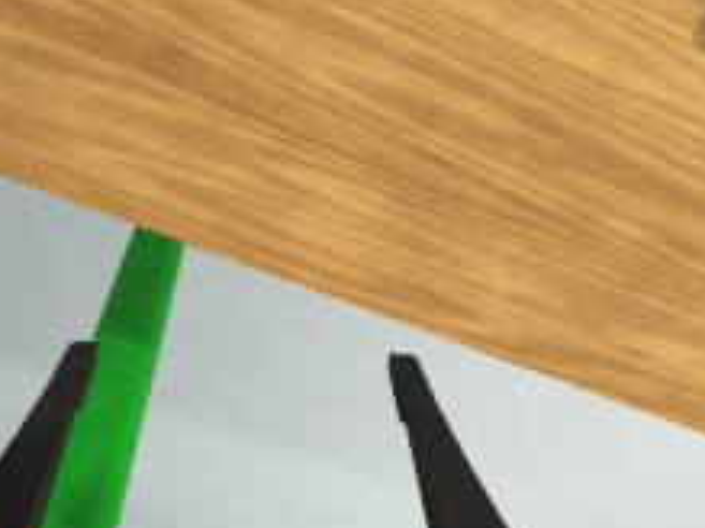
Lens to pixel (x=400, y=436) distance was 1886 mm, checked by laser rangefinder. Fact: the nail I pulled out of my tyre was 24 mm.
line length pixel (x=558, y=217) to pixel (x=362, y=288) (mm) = 123
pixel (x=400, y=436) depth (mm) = 1886
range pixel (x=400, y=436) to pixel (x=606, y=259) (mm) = 1540
